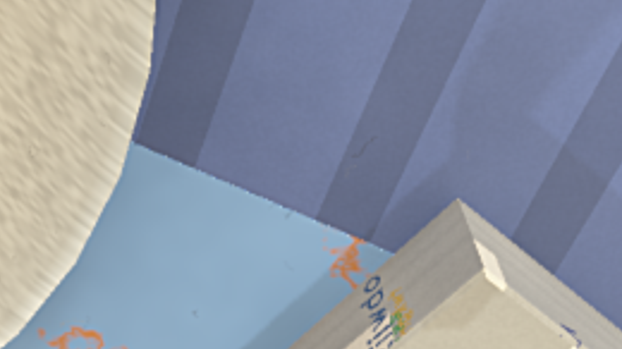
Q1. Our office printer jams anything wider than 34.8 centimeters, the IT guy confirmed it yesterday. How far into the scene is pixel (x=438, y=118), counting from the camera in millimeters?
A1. Roughly 159 millimetres

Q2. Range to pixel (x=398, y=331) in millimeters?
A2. Roughly 154 millimetres

